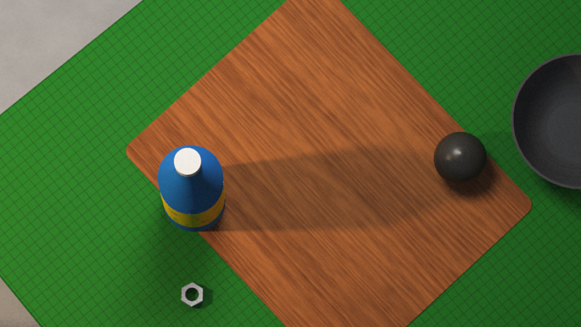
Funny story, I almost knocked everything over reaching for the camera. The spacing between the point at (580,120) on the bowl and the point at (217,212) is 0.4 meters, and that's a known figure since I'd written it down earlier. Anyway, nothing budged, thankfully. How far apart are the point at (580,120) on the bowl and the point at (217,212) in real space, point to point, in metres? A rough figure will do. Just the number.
0.4
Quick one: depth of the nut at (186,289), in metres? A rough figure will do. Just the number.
2.7
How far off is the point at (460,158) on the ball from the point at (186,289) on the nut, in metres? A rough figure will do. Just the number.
0.3
